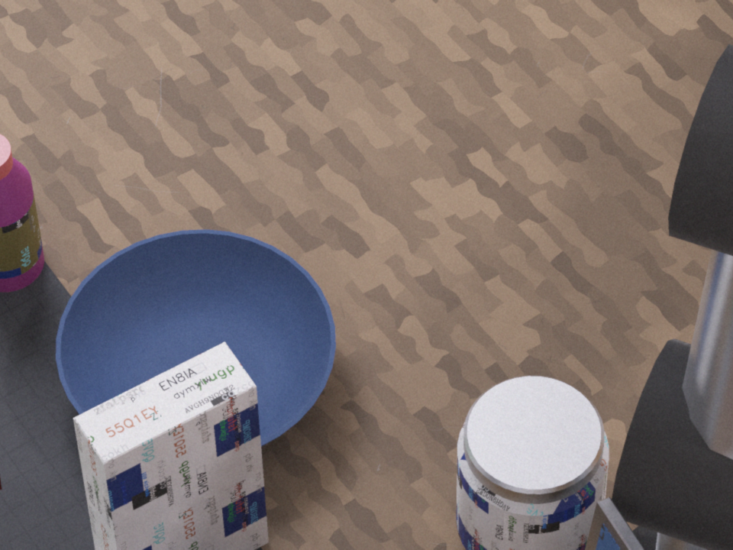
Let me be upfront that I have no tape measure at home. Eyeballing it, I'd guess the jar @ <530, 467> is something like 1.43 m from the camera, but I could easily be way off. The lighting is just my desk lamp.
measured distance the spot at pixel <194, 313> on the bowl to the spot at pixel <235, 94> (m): 0.18
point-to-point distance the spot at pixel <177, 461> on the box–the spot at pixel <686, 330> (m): 0.38
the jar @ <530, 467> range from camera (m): 1.83
